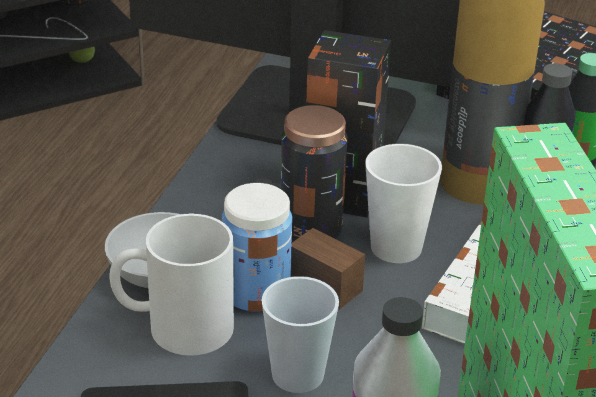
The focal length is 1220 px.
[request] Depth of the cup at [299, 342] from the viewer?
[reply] Around 107.3 cm.
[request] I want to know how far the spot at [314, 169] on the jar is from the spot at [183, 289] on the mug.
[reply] Around 20.8 cm.
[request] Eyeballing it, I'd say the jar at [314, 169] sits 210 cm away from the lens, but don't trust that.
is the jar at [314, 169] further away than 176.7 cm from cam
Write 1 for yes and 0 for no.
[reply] 0
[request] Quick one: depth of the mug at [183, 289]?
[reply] Around 111.1 cm.
